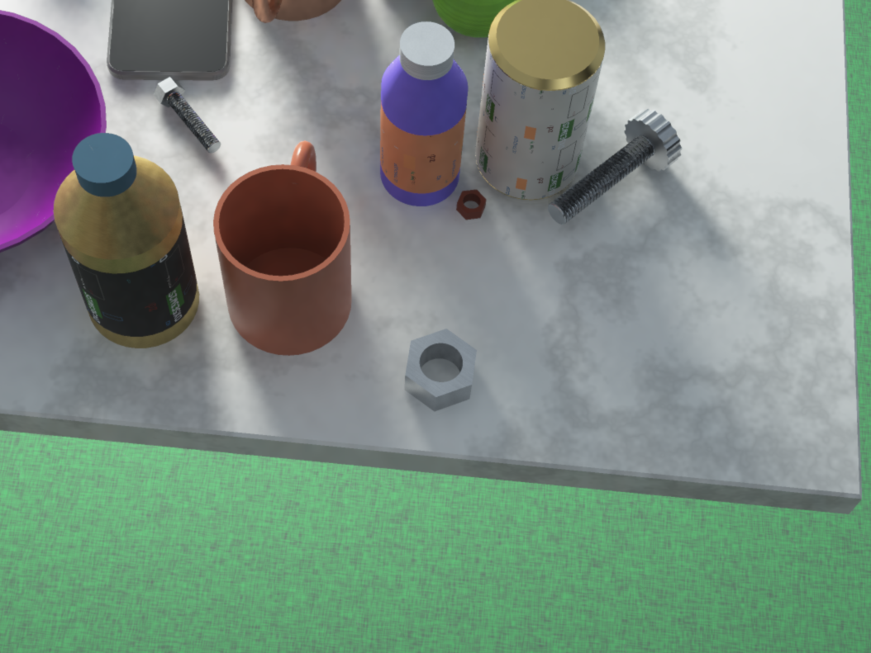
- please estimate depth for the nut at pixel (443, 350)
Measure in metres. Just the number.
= 0.86
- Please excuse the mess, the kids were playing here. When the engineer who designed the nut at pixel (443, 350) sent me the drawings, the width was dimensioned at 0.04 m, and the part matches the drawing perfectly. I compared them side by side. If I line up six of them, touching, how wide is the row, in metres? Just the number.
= 0.24
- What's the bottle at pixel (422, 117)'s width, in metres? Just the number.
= 0.05
